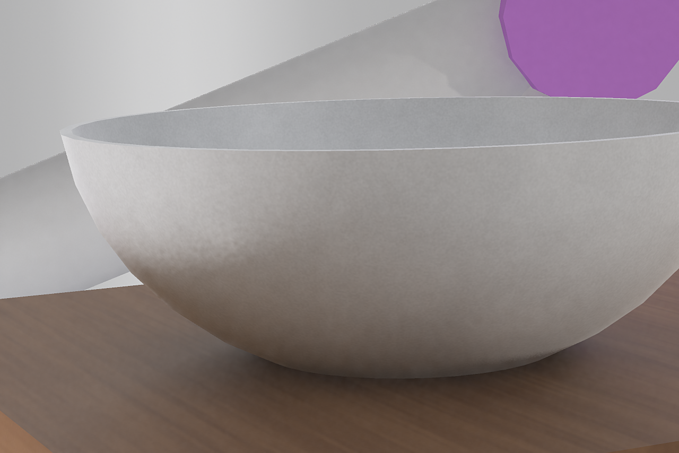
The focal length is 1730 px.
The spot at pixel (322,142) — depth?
21.5 inches
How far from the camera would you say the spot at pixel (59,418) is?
15.8 inches
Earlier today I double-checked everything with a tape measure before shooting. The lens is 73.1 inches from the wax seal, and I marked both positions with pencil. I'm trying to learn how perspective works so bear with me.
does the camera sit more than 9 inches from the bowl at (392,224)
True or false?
True
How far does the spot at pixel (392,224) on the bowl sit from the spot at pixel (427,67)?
23.1 inches
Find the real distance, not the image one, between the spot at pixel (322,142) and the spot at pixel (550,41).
16.5 inches
